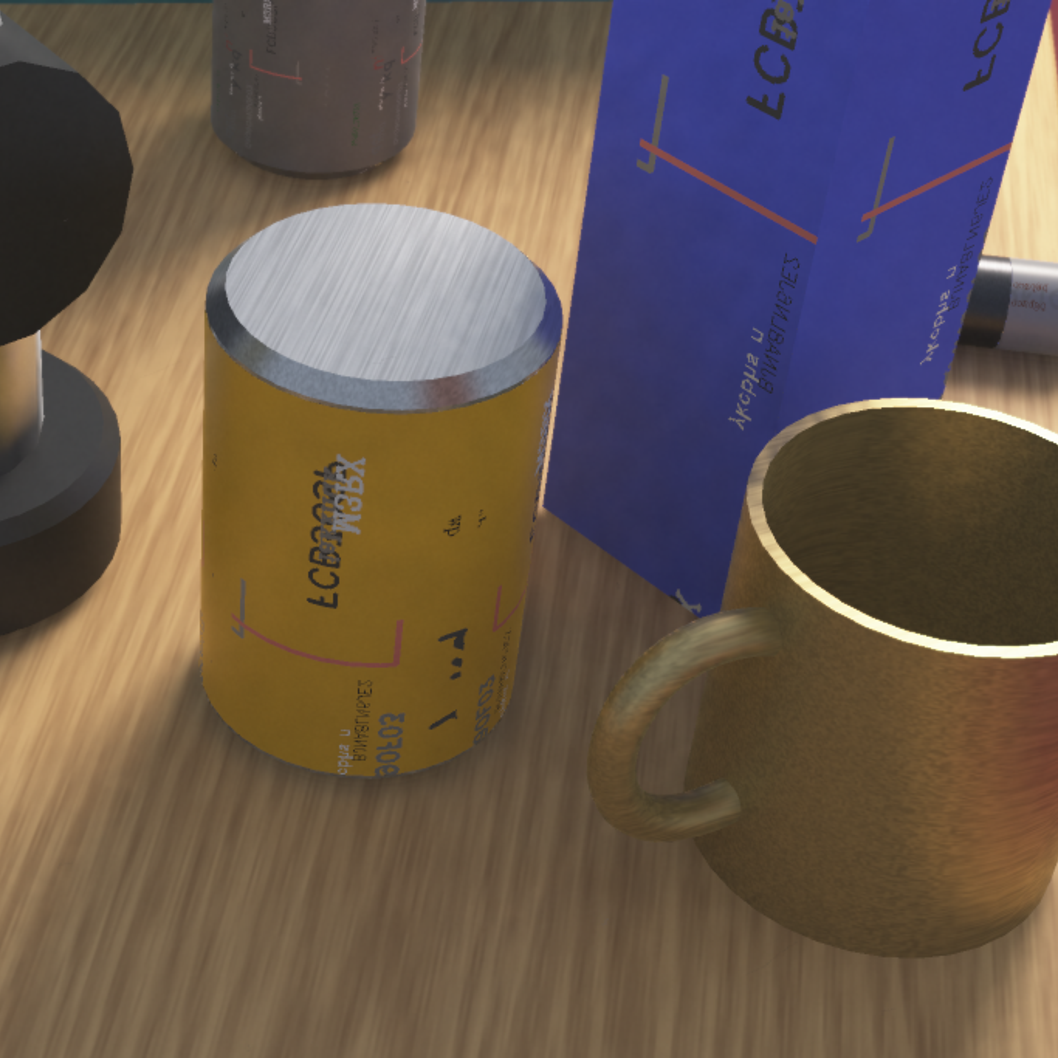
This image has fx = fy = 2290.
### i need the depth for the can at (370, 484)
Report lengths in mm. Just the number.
457

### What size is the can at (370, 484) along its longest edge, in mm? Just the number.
126

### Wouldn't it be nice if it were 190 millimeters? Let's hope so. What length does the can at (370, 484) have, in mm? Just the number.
126

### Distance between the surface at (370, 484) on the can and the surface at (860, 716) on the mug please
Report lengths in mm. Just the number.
106

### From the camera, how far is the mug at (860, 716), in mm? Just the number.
444

